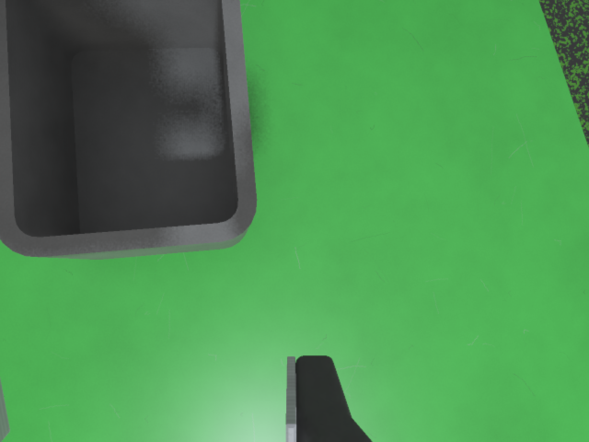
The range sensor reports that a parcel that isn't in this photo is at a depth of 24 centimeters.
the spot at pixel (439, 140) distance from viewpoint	30 centimeters
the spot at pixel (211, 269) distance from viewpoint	27.2 centimeters
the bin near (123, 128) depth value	27 centimeters
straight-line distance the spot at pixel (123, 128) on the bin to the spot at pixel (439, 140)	19.8 centimeters
